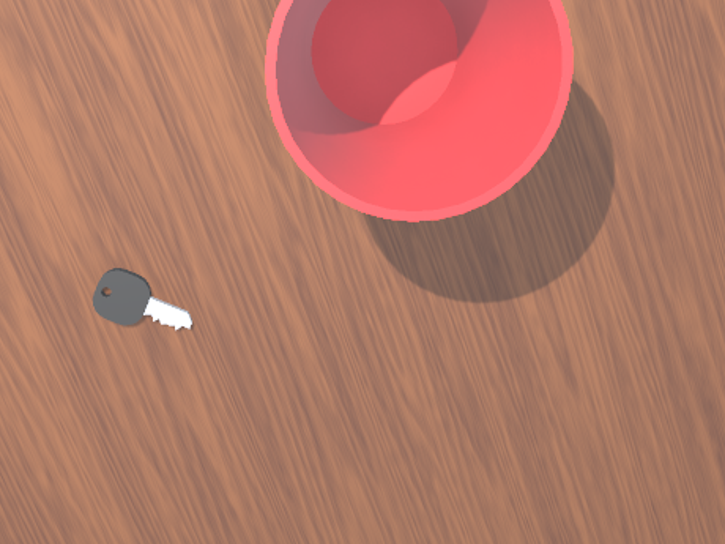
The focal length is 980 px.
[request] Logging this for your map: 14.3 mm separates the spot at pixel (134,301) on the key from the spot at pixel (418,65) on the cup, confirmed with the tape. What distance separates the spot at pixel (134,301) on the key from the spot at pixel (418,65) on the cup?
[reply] About 14.3cm, going by the photo. Is 14.3 mm a typo?
